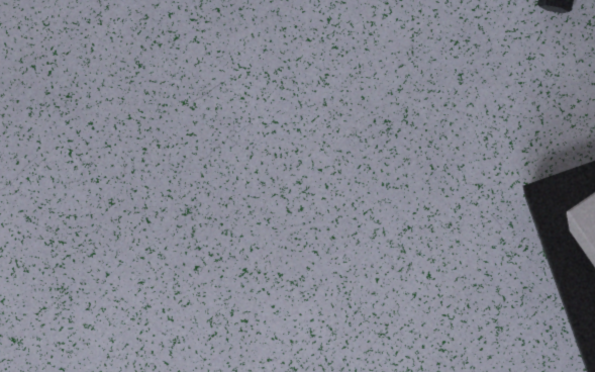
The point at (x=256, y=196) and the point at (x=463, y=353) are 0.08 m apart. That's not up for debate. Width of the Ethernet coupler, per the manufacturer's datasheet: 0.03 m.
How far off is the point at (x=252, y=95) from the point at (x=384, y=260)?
0.07 m

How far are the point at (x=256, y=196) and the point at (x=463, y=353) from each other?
It comes to 0.08 m.

